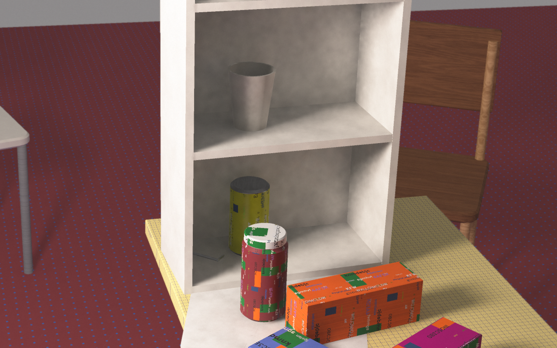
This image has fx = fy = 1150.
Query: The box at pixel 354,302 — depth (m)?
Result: 1.71
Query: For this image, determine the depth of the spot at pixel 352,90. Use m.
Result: 1.97
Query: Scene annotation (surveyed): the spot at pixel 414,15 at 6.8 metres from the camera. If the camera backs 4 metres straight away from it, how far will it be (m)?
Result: 10.8
